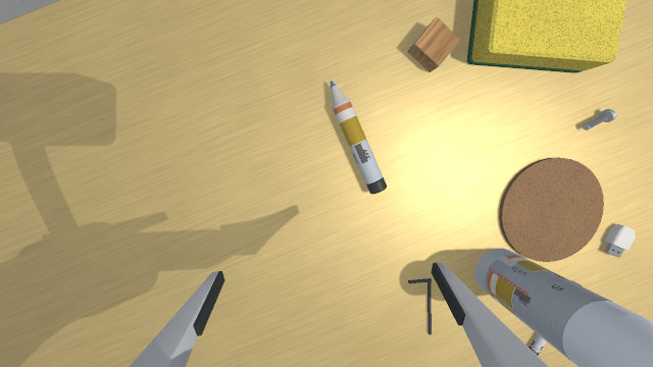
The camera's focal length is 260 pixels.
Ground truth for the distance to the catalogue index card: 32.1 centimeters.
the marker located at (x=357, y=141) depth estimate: 21.4 centimeters
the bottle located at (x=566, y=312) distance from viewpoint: 16.6 centimeters
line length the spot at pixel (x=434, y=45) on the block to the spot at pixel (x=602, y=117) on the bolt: 17.1 centimeters
